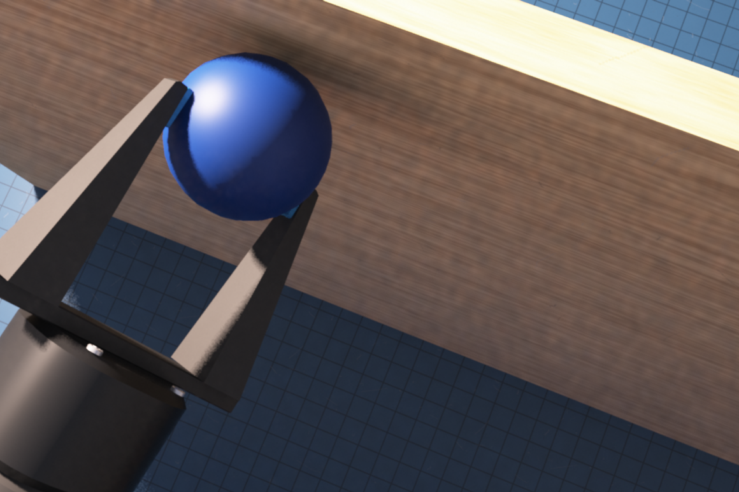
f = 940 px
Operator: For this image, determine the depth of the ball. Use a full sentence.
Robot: The z-distance from the camera to the ball is 11.5 inches.
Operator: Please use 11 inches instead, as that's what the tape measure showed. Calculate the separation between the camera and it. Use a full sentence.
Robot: The scene depth at the ball is 11 inches.
